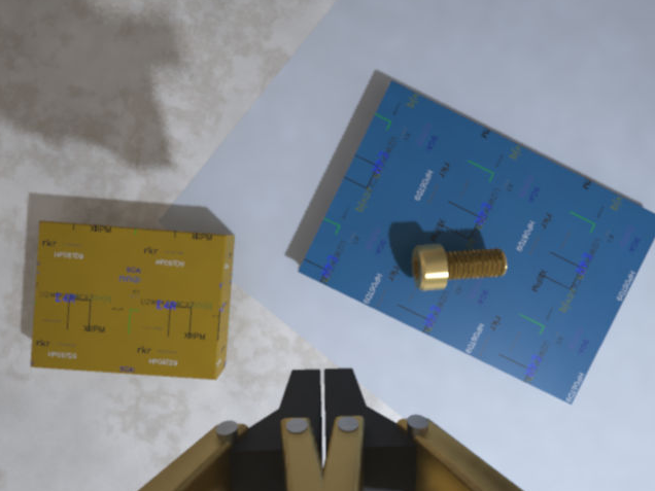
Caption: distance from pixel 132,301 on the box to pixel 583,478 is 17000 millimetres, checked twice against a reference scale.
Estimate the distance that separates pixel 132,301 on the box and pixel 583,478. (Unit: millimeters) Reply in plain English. I think there's been a mix-up: it looks like 290 millimetres, not 17000 millimetres.
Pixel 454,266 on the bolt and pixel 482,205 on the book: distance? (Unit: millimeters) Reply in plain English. It's about 44 millimetres.
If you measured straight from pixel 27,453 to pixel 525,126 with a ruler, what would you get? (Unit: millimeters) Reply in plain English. About 360 millimetres, straight-line.
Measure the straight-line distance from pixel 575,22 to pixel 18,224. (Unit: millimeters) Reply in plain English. Just about 356 millimetres.
